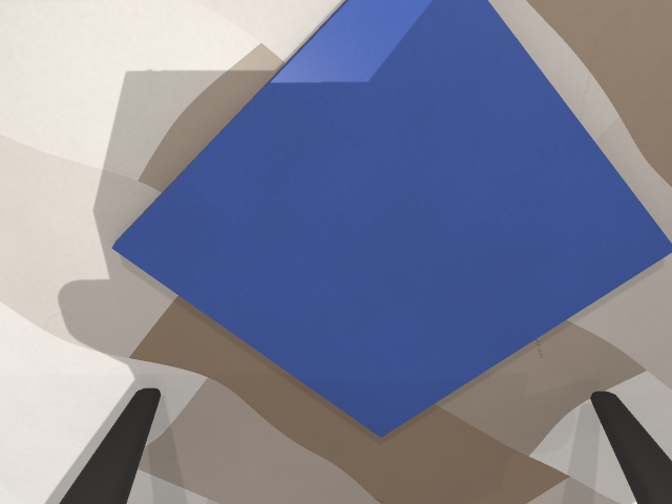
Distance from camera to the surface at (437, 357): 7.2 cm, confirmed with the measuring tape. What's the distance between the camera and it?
7.2 cm
